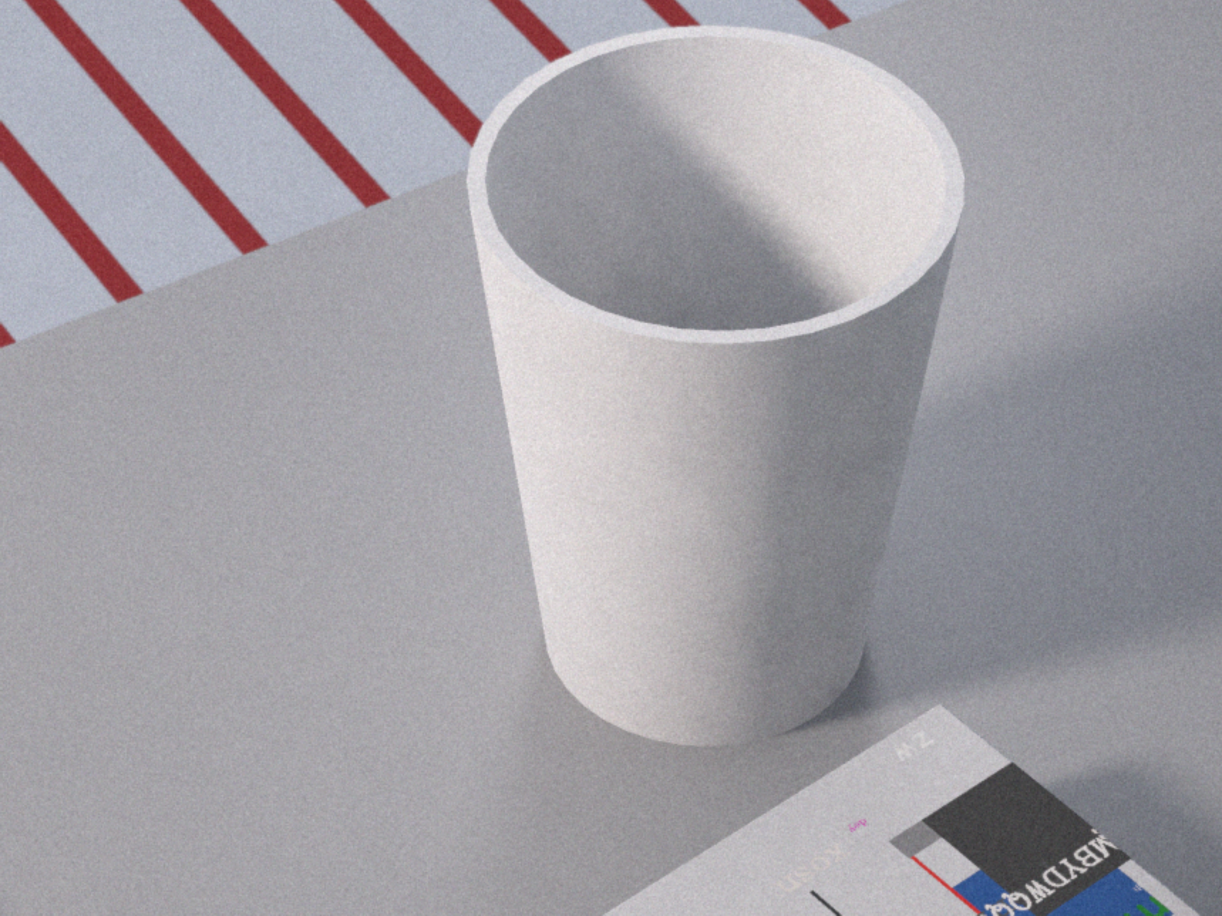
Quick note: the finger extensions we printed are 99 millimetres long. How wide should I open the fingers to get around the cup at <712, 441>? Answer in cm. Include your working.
Depth ≈ 79.1 cm
Opposite edges: (507, 420), (931, 345)
Span in pixels = √((931 − 507)² + (420 − 345)²) = 431 px
Focal length ≈ 4820 px
Physical span = depth × span in pixels ÷ focal length = 79.1 × 431 ÷ 4820 = 7.1 cm
